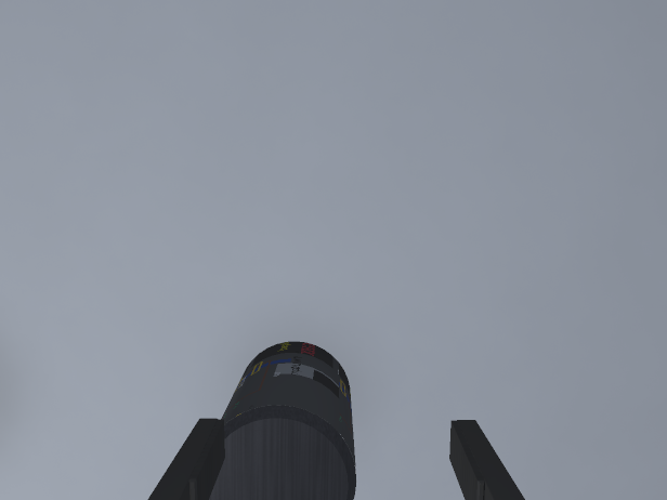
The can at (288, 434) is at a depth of 0.241 meters.
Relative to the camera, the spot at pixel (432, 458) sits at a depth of 0.359 meters.
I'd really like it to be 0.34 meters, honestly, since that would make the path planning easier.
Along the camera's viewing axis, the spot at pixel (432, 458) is 0.359 meters out.
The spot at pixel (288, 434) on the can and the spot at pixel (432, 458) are 0.158 meters apart.
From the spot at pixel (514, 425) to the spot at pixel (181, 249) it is 0.253 meters.
